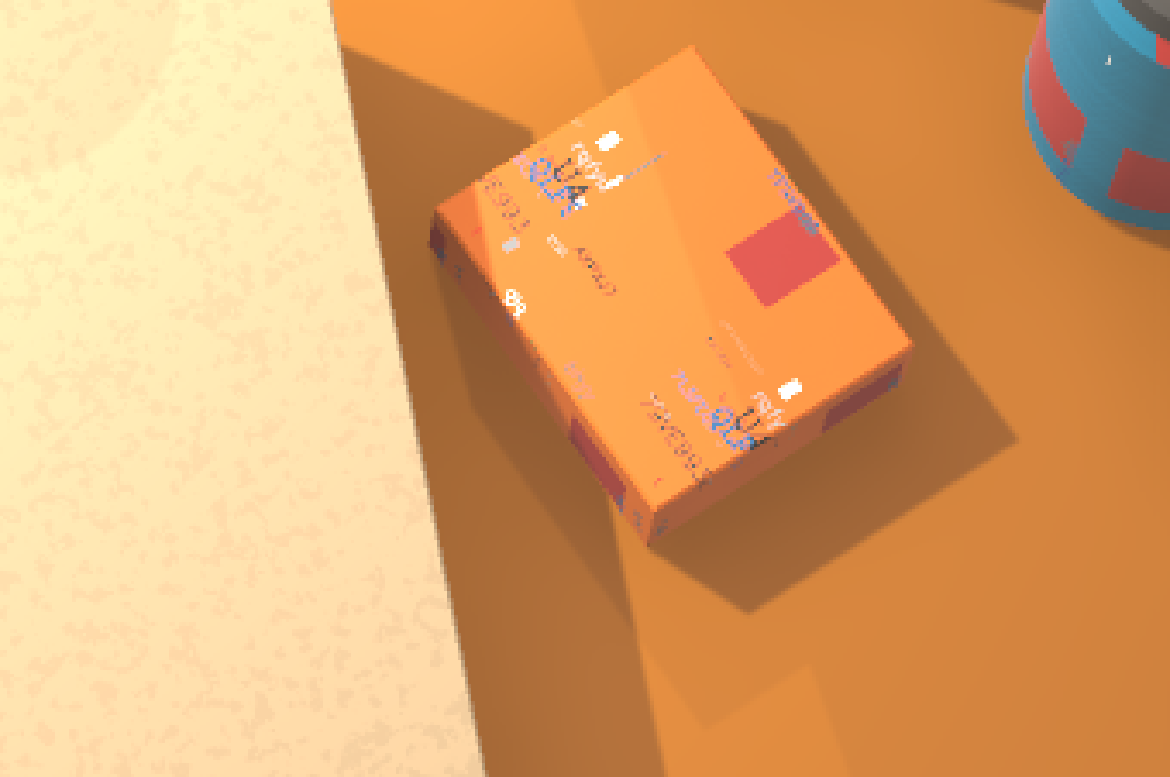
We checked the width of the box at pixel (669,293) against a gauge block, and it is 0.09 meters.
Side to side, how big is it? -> 0.09 meters.
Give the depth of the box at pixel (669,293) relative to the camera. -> 2.18 meters.
